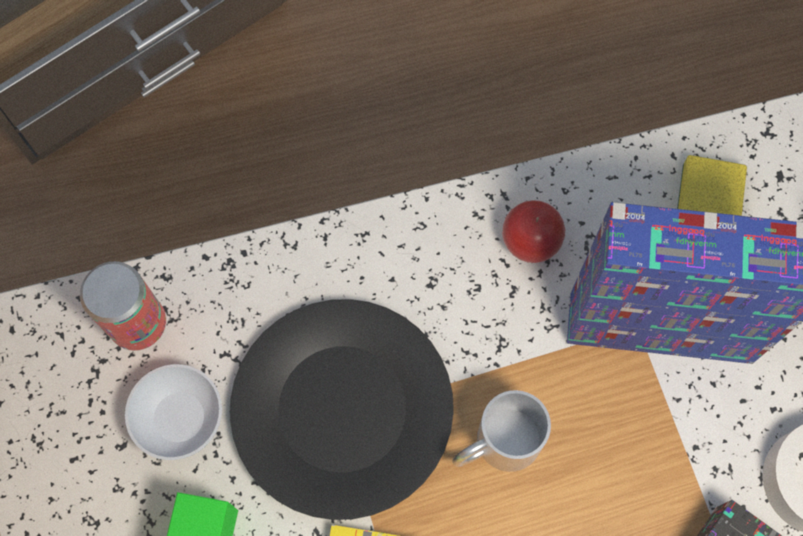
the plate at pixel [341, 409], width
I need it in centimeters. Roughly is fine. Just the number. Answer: 24
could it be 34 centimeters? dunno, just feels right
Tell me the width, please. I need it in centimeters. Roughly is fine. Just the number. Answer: 24
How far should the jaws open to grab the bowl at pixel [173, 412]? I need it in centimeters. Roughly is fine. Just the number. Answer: 10
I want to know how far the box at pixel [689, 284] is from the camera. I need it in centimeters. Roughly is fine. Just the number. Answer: 105
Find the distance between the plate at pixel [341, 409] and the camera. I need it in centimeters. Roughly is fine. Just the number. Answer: 126
